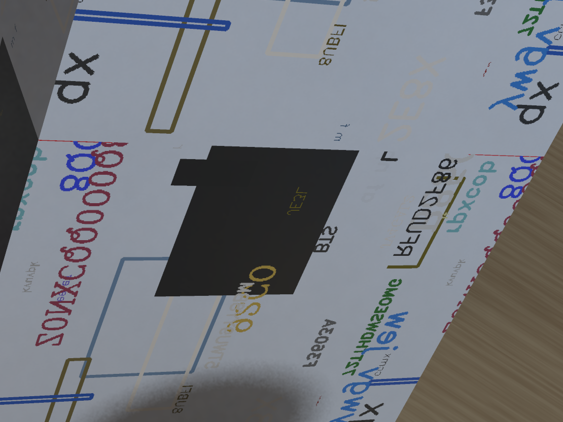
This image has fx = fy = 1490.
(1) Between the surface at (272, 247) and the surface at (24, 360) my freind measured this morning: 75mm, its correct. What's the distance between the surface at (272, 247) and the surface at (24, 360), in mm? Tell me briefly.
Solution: You said it's 75mm.
